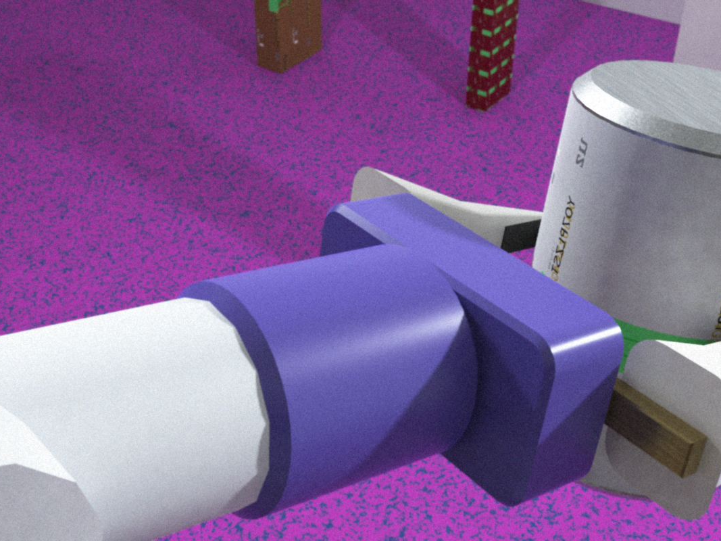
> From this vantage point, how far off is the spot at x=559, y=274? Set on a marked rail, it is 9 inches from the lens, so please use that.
9 inches
